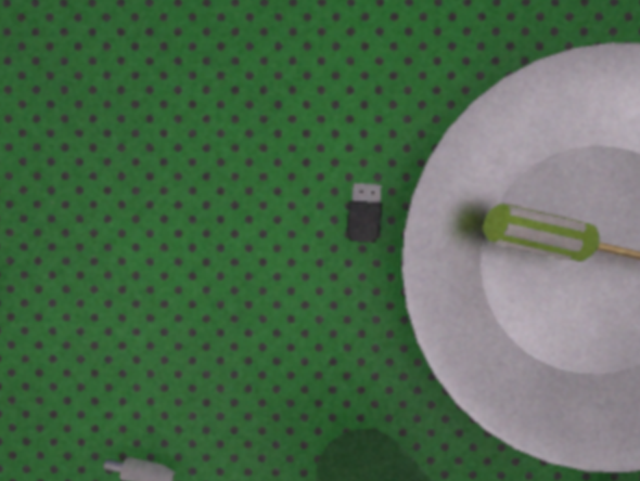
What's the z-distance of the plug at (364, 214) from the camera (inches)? 9.5
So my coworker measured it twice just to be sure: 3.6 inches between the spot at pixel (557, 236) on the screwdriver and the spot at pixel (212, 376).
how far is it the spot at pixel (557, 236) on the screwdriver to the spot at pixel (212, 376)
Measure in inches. 3.6
